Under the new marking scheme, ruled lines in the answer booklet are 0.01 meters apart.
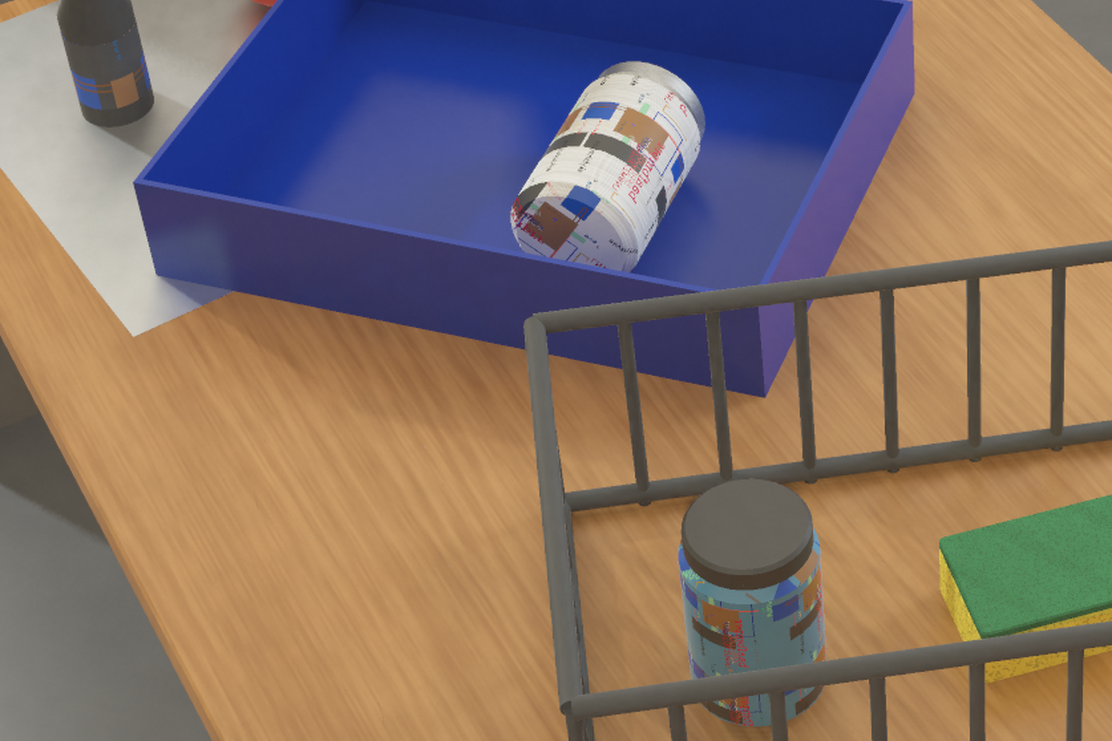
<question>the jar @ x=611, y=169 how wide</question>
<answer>About 0.08 meters</answer>
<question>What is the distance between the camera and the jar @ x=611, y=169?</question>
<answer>About 1.73 meters</answer>
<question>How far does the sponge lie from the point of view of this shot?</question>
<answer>About 1.52 meters</answer>
